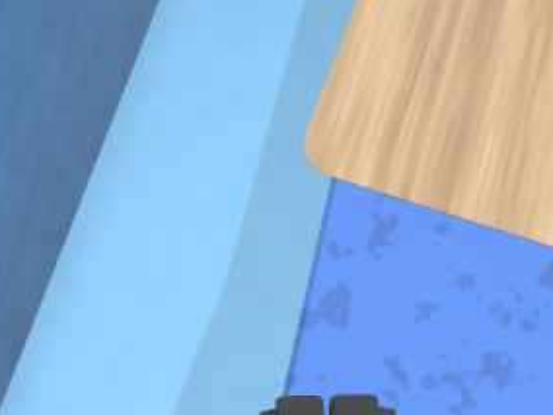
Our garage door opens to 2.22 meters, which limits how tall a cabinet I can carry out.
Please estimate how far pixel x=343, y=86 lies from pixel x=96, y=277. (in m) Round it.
0.68

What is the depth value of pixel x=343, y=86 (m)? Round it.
0.26

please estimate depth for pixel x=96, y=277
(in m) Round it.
0.88

